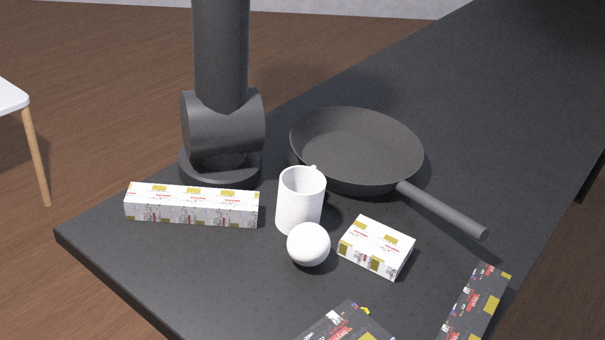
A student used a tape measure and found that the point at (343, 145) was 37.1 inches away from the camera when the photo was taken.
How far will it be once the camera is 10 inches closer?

It works out to 27.1 inches.

